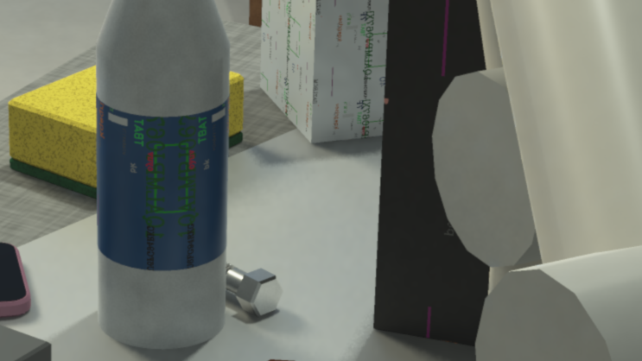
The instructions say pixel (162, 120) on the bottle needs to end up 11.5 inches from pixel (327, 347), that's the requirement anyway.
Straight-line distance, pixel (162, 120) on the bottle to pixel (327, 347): 5.4 inches.
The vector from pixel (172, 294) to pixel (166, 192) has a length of 2 inches.
